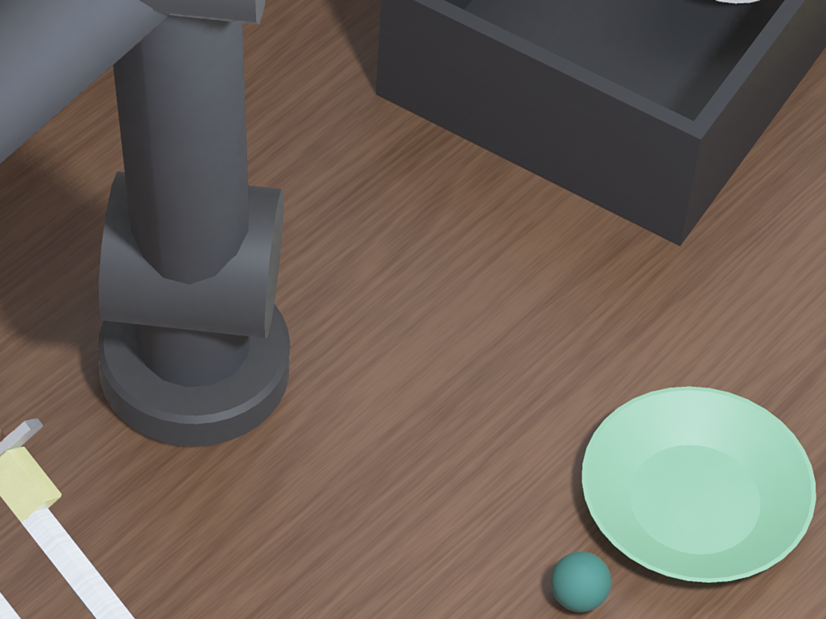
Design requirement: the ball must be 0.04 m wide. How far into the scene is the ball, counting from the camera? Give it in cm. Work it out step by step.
True span ≈ 3.9 cm
Opposite edges: (559, 602), (601, 561)
Apparent span = √((601 - 559)² + (602 - 561)²) = 59 px
Focal length ≈ 3010 px
Depth = focal length · true span / apparent span = 3010 · 3.9 / 59 = 199.0 cm
